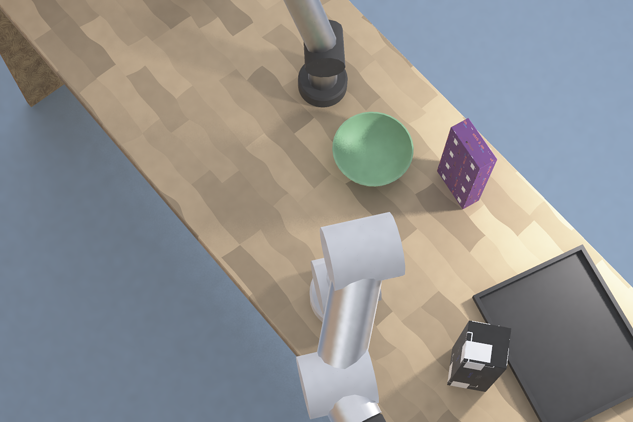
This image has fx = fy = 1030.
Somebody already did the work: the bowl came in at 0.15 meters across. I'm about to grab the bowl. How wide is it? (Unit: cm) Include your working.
True span ≈ 15.0 cm (your figure)
Answer: 15.0 cm
